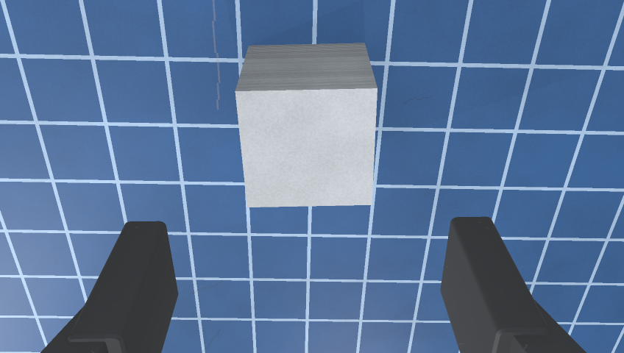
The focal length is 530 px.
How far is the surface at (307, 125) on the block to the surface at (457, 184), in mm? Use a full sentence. The Euclidean distance from the surface at (307, 125) on the block to the surface at (457, 184) measures 98 millimetres.
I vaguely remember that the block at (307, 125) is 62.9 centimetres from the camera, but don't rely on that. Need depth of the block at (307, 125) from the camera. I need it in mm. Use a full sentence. Along the camera's viewing axis, the block at (307, 125) is 178 millimetres out.
